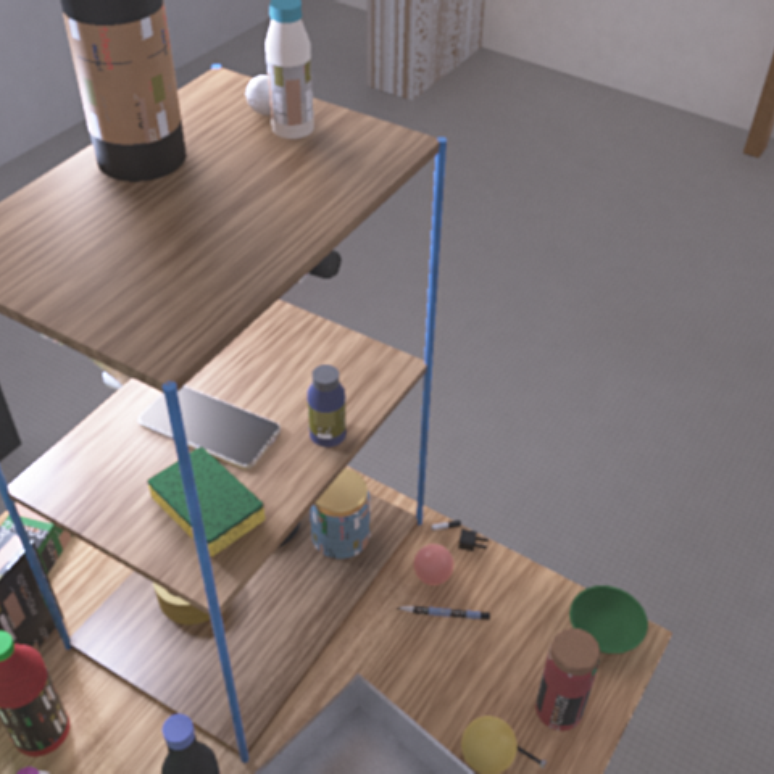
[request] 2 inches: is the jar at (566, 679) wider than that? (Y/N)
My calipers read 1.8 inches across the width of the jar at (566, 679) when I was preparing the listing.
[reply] N.
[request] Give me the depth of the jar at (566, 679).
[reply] The camera sees the jar at (566, 679) at a depth of 37.1 inches.
